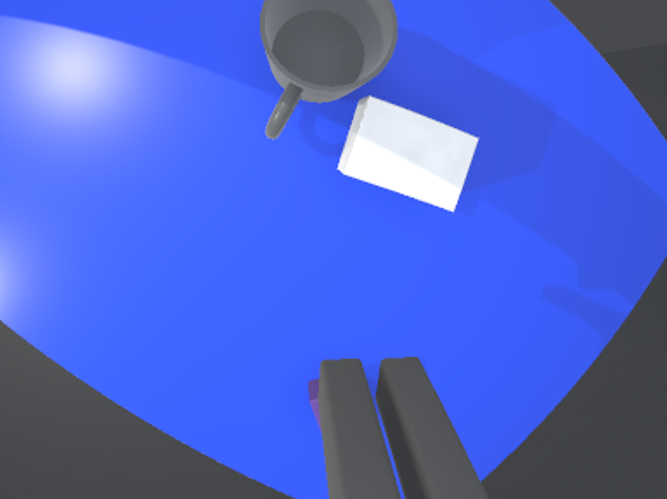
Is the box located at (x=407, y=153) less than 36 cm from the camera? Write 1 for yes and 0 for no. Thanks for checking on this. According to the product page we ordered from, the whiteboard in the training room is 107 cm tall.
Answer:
1
